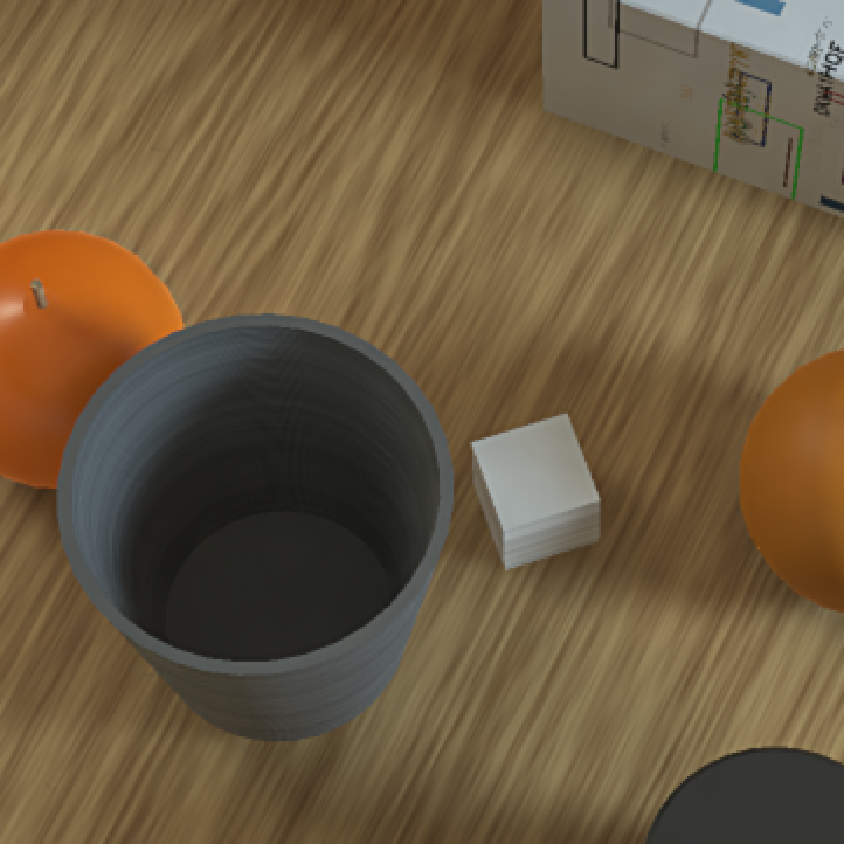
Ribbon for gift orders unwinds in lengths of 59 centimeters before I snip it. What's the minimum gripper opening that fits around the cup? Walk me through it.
Depth ≈ 75.0 cm
Opposite edges: (129, 642), (412, 380)
Apparent size = √((412 - 129)² + (642 - 380)²) = 386 px
Focal length ≈ 3430 px
True size = depth × apparent size / focal length = 75.0 × 386 / 3430 = 8.4 cm
